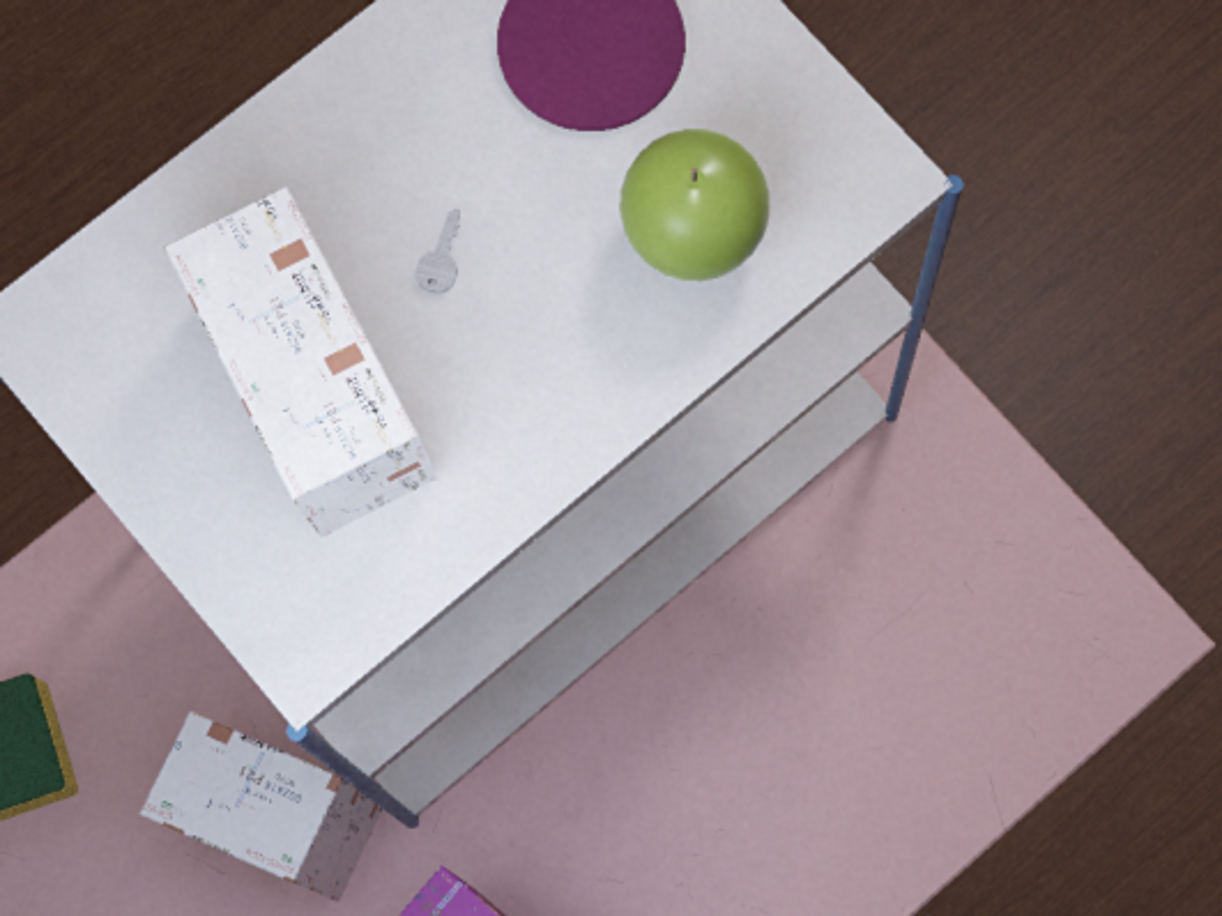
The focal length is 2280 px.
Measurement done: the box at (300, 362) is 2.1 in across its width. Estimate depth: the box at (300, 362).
35.6 in

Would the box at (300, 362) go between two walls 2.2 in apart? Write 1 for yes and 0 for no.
1

